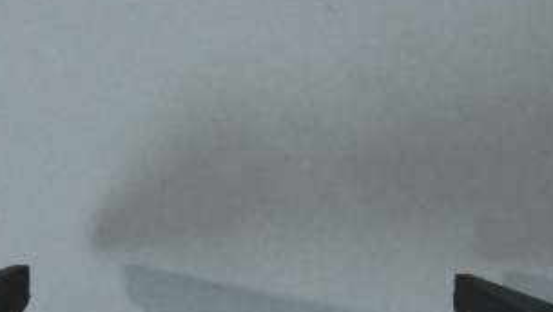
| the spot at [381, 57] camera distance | 15.2 centimeters |
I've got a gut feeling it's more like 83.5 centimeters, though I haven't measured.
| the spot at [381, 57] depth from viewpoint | 15.2 centimeters |
